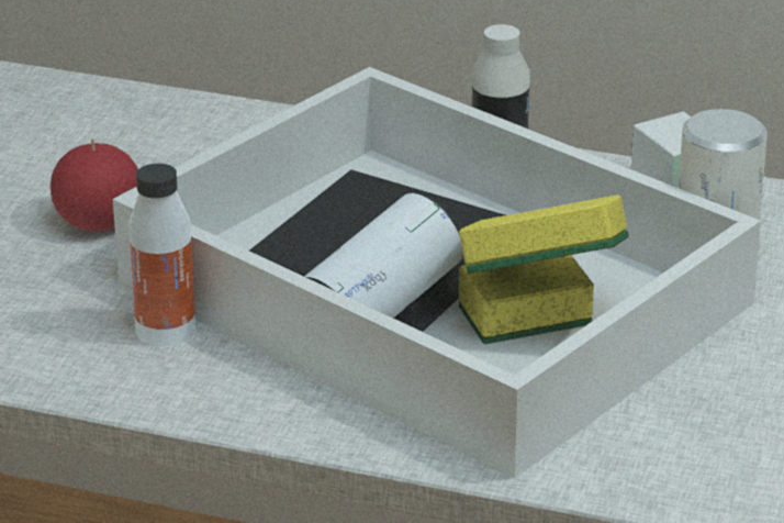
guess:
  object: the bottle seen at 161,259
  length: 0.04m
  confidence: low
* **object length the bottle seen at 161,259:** 0.14m
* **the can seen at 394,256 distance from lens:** 1.78m
